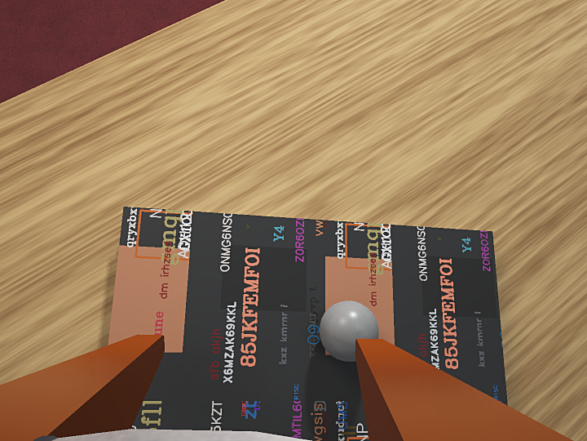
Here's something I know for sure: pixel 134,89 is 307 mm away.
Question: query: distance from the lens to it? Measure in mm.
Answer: That's 307 mm.

